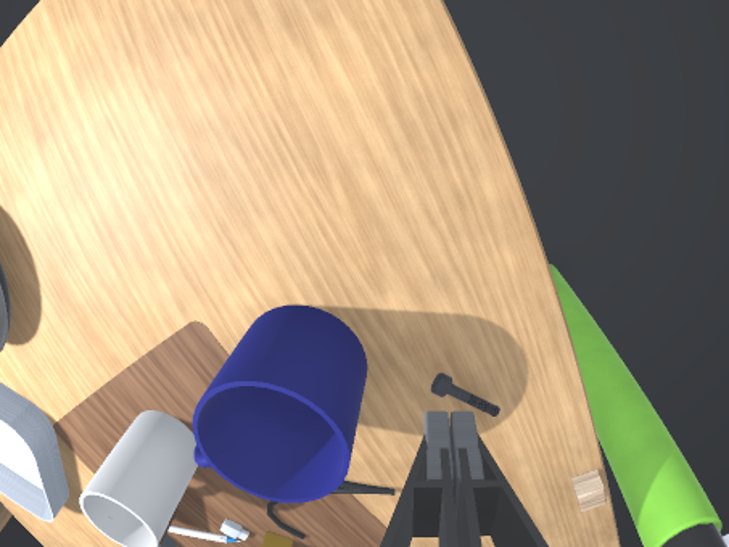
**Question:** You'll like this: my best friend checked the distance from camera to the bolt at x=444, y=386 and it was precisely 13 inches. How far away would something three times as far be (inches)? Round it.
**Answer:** It works out to 39 inches.

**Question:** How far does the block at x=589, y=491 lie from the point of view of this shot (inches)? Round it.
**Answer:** 14 inches.

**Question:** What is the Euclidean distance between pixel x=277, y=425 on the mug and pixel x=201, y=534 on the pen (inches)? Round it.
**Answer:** Straight line: 10 inches.

